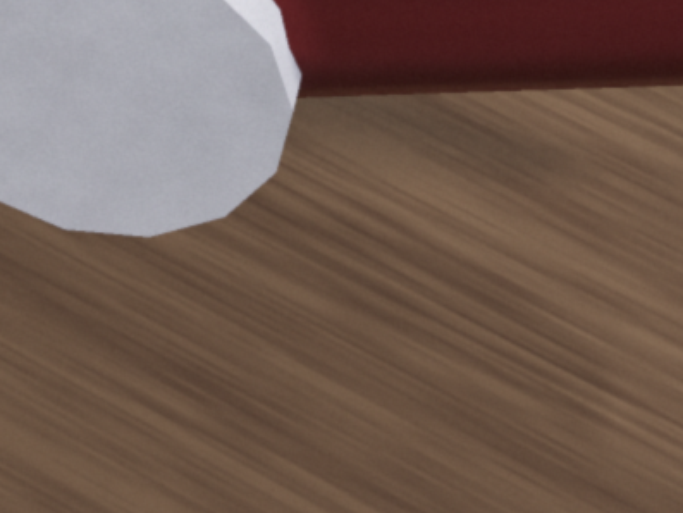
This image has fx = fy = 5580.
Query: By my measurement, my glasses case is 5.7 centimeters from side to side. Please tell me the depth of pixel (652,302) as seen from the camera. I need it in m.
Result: Close to 1.57 meters.
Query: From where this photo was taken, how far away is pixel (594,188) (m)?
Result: Estimated at 1.6 meters.
